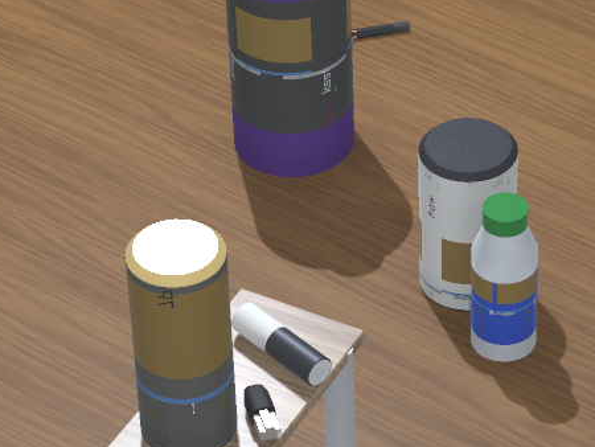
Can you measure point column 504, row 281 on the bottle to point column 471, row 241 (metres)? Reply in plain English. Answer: Approximately 0.05 metres.
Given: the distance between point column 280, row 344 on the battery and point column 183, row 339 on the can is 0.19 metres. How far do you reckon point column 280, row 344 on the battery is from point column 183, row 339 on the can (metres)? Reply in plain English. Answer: Based on your figure, 0.19 metres.
